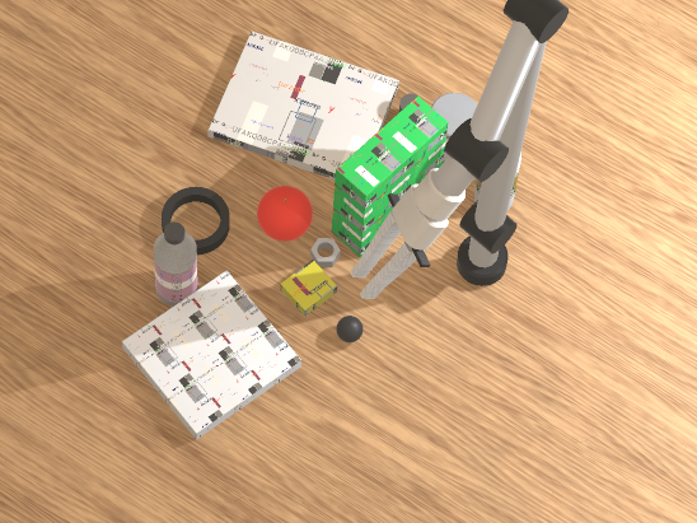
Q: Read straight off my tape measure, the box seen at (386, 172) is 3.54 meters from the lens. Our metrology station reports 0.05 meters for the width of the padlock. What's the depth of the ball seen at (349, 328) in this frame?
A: 3.6 meters
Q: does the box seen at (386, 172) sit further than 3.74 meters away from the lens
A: no
